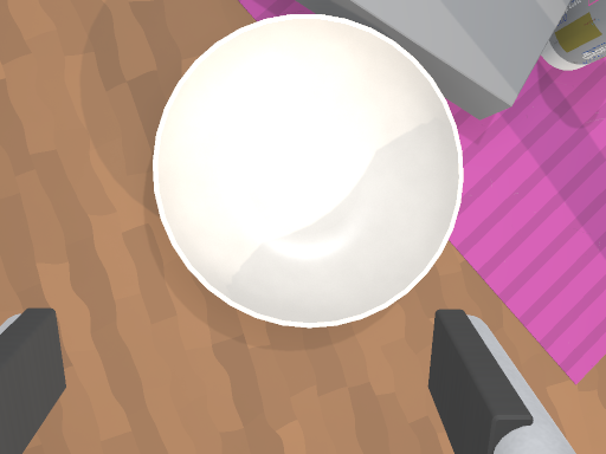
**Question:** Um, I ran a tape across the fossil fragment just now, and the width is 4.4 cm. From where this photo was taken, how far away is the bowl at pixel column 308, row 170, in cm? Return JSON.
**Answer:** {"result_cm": 37.3}

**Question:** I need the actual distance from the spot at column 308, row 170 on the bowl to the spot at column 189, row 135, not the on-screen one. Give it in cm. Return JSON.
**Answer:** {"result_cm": 8.2}

